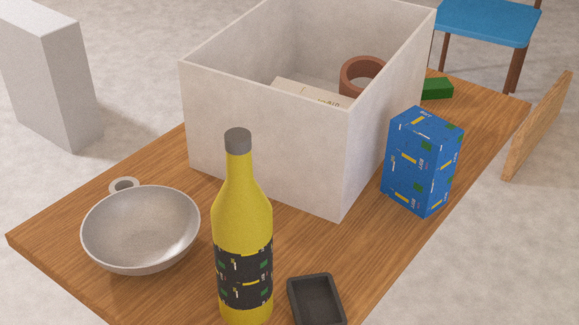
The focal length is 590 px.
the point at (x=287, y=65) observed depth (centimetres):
130
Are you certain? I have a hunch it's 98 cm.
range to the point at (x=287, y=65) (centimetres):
130
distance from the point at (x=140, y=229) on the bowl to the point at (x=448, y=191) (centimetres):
51
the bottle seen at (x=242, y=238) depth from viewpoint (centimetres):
70
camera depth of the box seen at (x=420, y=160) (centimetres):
93
